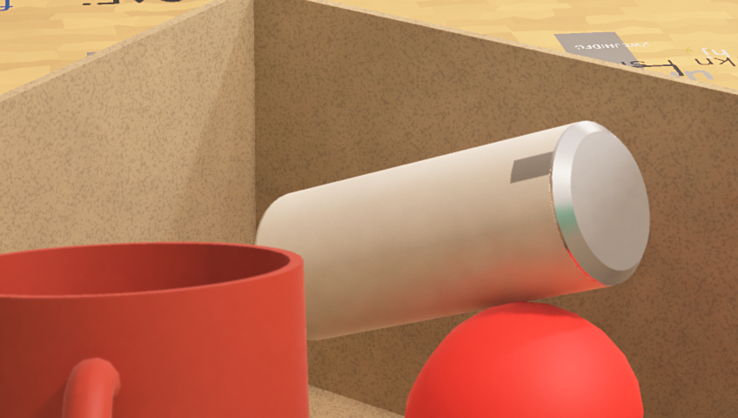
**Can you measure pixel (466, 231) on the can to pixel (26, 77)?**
58 cm

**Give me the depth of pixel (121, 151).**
74 cm

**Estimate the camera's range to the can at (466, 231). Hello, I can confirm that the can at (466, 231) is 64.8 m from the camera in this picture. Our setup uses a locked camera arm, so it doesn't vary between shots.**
That 64.8 m doesn't fit this picture. I'd estimate 64.8 cm.

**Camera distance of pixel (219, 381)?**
44.8 cm

